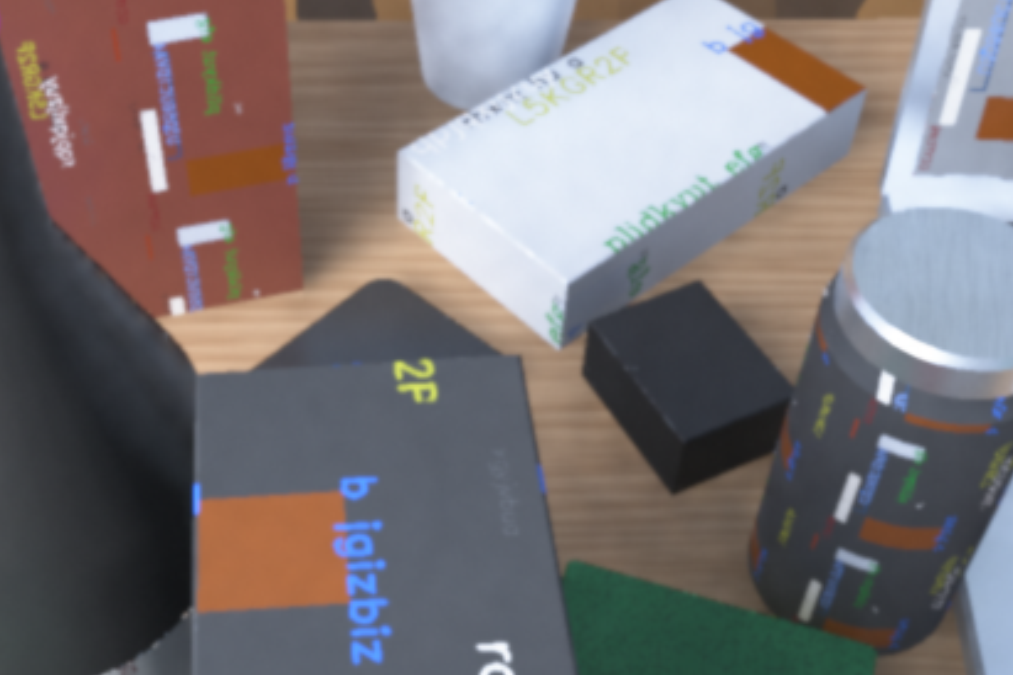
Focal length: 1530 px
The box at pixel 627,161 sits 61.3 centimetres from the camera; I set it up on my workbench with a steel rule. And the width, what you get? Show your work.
Depth ~ 61.3 cm, as given
Opposite edges: (568, 54), (700, 253)
Size in pixels = sqrt((700 - 568)**2 + (253 - 54)**2) = 239 px
Real size = depth * size in pixels / focal length = 61.3 * 239 / 1530 = 9.6 cm
